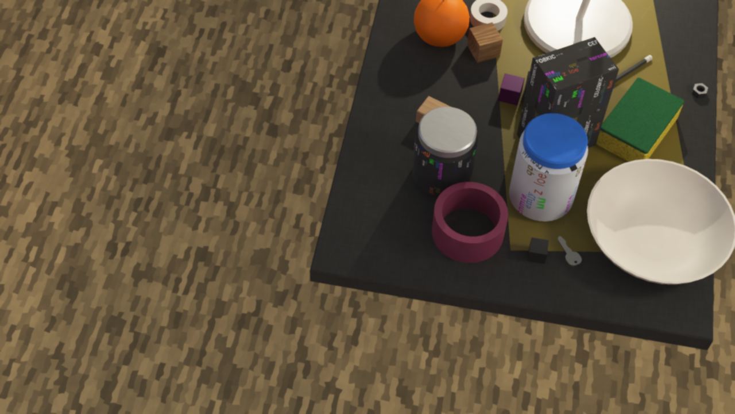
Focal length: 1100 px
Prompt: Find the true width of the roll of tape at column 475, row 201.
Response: Roughly 0.09 m.

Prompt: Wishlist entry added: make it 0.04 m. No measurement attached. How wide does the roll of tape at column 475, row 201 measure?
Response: Roughly 0.09 m.

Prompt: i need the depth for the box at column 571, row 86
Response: It's 1.41 m away.

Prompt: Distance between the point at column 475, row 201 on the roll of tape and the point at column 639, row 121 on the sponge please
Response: About 0.26 m.

